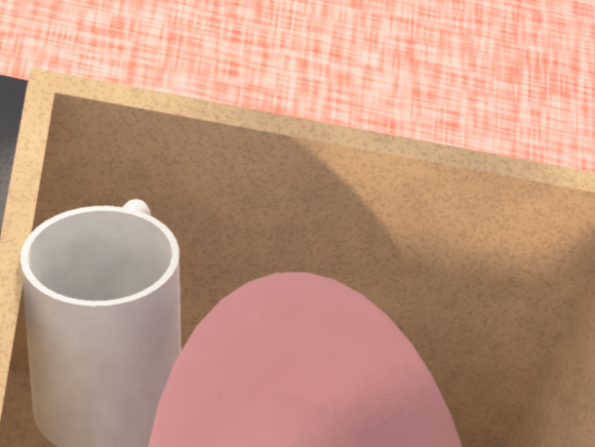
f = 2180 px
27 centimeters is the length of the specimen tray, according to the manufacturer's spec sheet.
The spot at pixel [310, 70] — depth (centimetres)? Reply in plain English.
The depth at the spot at pixel [310, 70] is 223.1 centimeters.
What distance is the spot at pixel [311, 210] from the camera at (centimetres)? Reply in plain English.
The depth at the spot at pixel [311, 210] is 104.6 centimeters.
